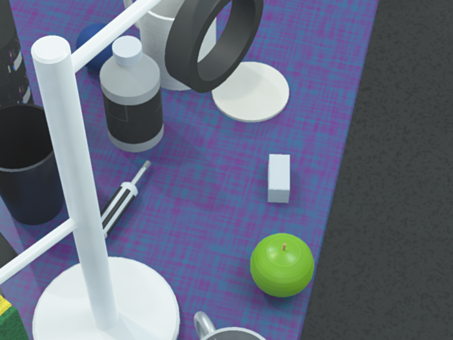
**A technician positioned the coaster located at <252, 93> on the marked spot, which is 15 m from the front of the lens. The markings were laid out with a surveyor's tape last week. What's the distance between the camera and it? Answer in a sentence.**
About 1.085 m, going by the photo. Is 15 m a typo?

